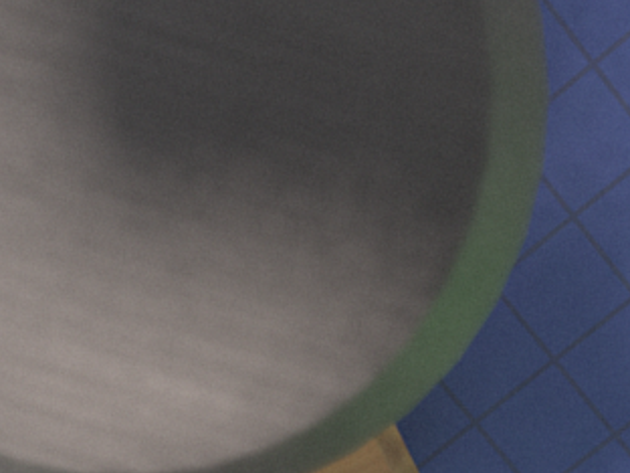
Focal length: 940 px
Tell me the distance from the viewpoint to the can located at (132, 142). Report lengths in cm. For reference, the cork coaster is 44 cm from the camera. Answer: 5.7 cm.
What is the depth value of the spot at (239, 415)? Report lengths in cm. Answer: 5.8 cm.
